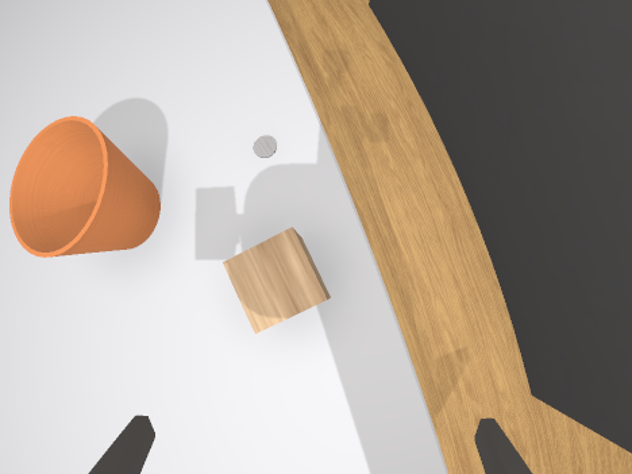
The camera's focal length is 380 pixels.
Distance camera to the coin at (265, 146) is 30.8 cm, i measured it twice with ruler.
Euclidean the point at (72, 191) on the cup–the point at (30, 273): 12.7 cm
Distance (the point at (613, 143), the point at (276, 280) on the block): 46.8 cm
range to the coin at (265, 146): 30.8 cm
